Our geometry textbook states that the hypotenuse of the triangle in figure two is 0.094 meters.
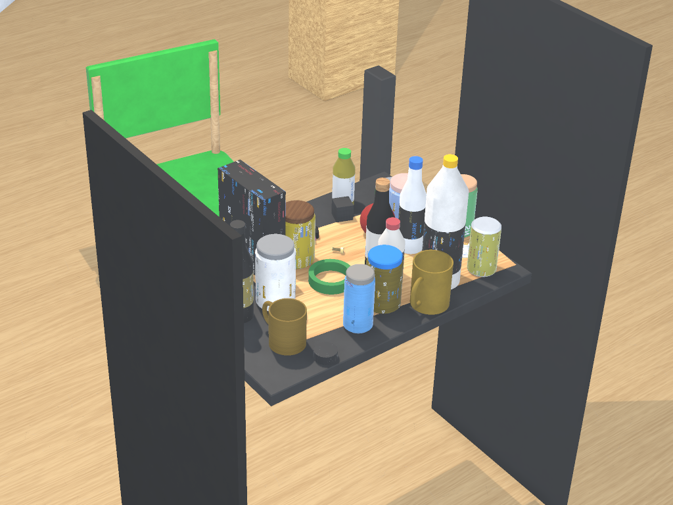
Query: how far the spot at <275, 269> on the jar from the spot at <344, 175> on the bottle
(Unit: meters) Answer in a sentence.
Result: I get 0.4 meters.
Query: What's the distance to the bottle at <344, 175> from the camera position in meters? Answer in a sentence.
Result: I'd estimate 3 meters.
